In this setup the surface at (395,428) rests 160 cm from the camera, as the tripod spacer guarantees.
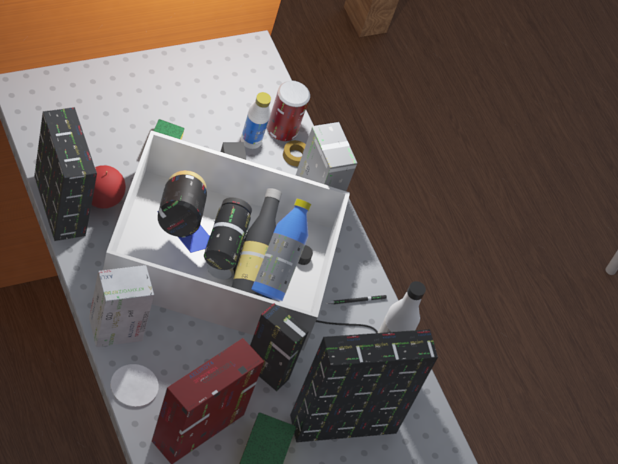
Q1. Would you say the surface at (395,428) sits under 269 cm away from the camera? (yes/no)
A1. Yes

